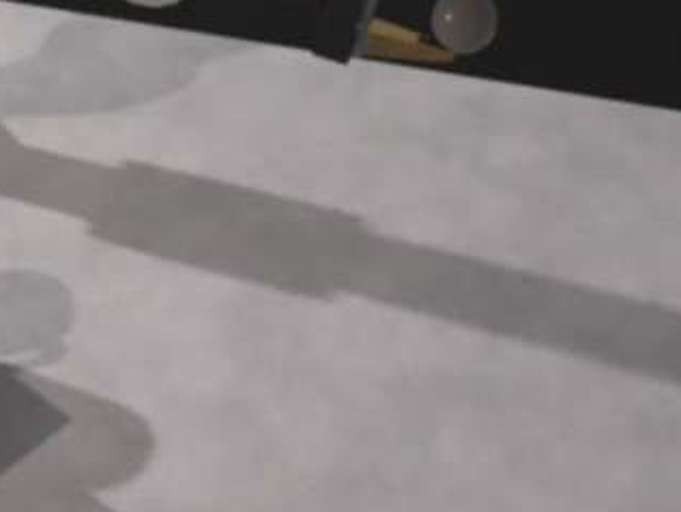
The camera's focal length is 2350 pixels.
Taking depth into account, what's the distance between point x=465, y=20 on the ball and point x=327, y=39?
Around 0.3 feet, point to point.

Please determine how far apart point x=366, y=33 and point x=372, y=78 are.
Around 1 foot, point to point.

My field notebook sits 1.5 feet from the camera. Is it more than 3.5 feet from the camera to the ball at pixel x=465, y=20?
yes

